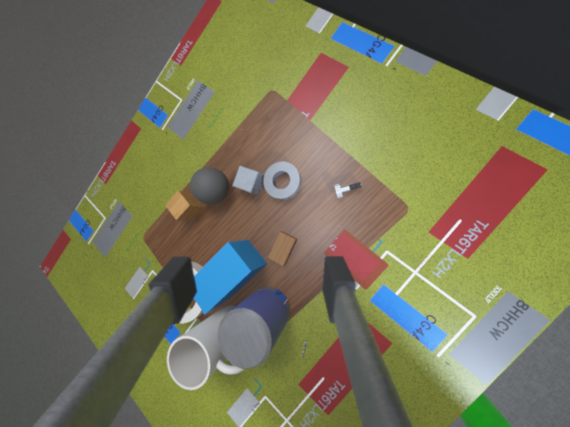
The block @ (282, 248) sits 35 cm from the camera.
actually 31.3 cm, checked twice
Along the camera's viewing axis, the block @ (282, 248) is 31.3 cm out.
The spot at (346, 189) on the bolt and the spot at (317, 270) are 12.8 cm apart.
